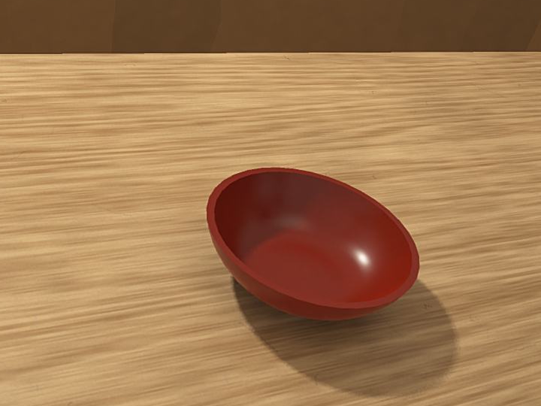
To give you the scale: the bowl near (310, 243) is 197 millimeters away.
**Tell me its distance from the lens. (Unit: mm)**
197 mm

